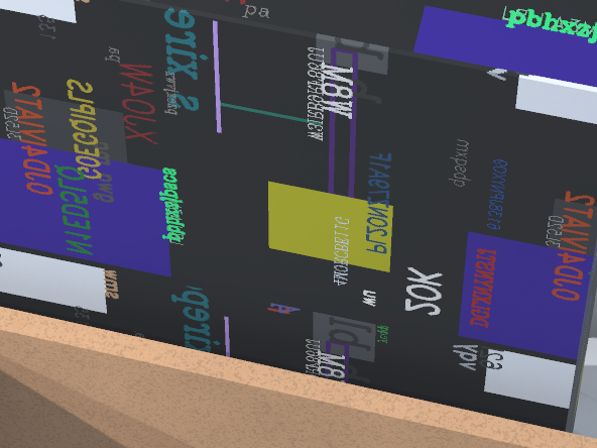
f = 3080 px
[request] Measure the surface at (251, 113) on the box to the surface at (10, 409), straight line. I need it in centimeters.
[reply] 16.1 cm
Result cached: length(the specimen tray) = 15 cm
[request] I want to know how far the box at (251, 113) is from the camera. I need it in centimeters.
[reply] 73.2 cm
